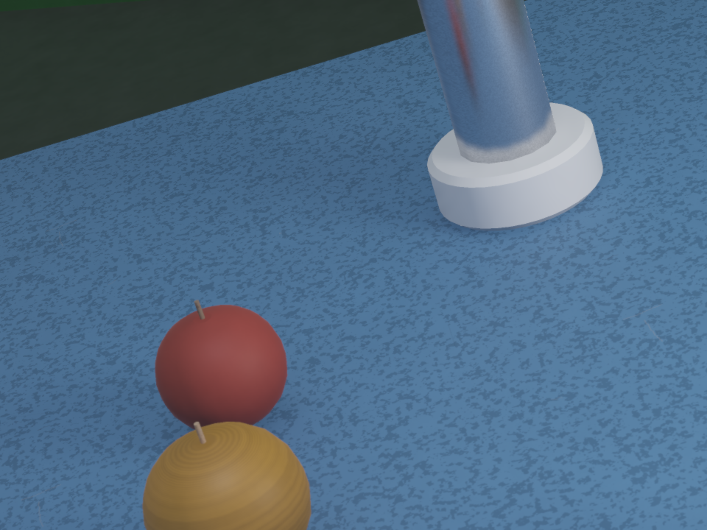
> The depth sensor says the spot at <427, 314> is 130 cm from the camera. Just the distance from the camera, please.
130 cm.
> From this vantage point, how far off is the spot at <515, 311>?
127.1 cm.
